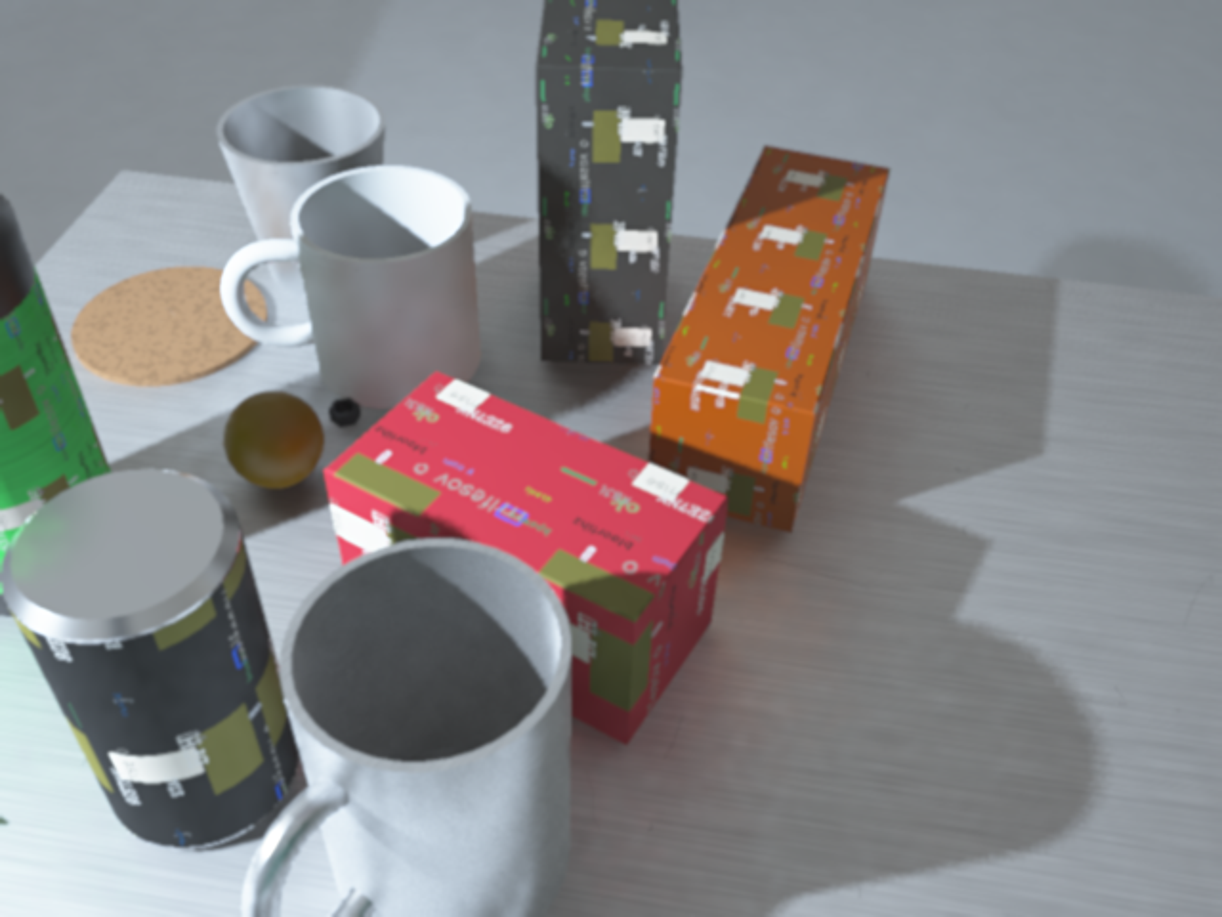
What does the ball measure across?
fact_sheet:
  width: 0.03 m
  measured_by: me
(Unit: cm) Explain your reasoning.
Actual span ≈ 3.0 cm (as stated)
No estimate is needed, so the answer is 3.0 cm.
